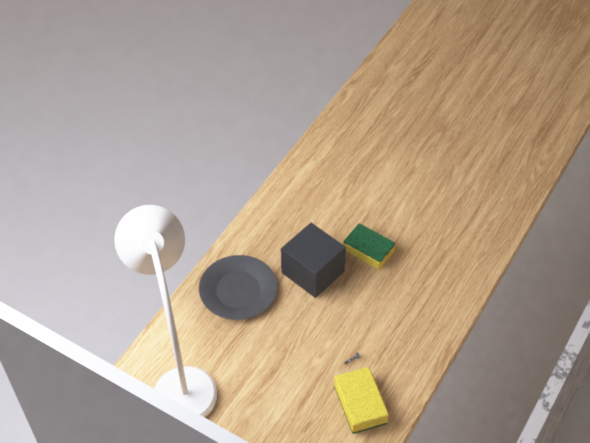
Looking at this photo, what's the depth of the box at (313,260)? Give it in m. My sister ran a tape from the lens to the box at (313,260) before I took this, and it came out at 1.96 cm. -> It looks closer to 1.96 m, so I'd double-check that 1.96 cm.
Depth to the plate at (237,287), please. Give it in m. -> Its depth is about 2.02 m.
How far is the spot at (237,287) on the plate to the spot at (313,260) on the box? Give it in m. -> Around 0.17 m, point to point.
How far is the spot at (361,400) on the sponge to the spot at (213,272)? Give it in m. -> Straight line: 0.41 m.
